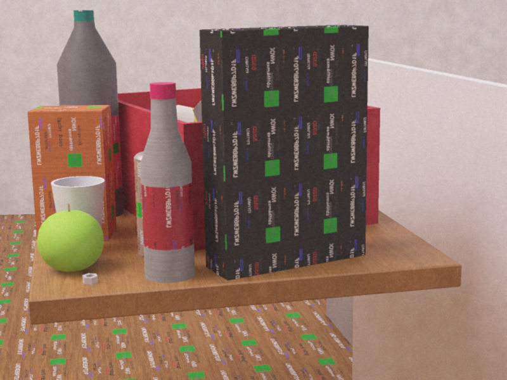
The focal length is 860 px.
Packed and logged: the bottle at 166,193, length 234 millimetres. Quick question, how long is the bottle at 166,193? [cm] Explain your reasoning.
Physical size ≈ 23.4 cm (given)
Answer: 23.4 cm
